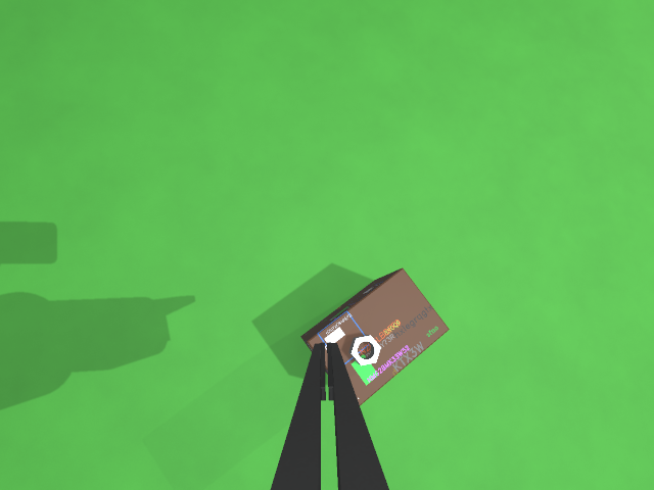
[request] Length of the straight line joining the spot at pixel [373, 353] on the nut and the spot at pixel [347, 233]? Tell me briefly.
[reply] Straight line: 125 millimeters.
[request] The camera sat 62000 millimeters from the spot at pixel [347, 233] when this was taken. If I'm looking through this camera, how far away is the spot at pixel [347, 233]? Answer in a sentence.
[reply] It looks closer to 313 millimeters, so I'd double-check that 62000 millimeters.
